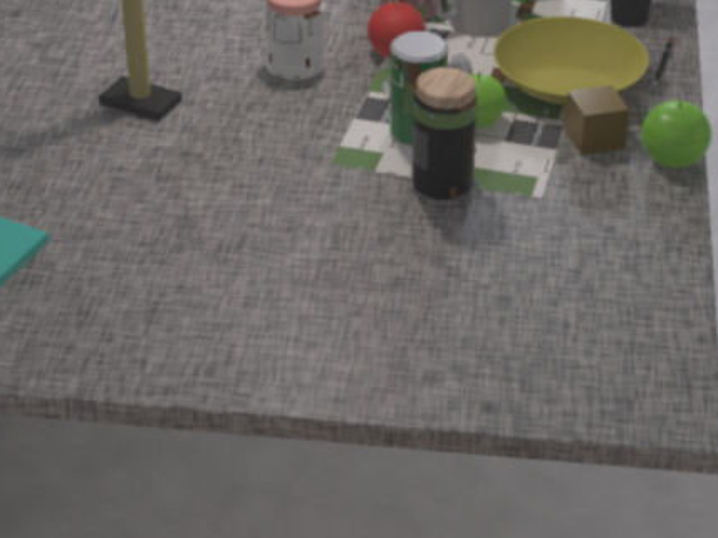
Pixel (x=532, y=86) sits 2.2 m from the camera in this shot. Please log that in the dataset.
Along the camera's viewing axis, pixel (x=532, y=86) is 2.2 m out.
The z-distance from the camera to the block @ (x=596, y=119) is 2.06 m.
